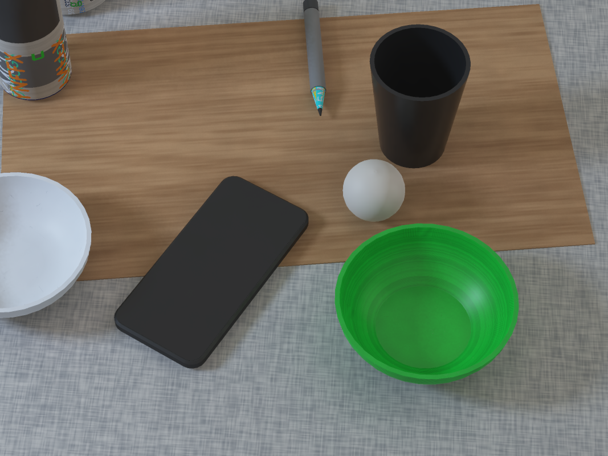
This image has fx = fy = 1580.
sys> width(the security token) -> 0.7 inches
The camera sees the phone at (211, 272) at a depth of 40.9 inches.
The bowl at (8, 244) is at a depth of 41.6 inches.
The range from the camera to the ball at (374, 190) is 41 inches.
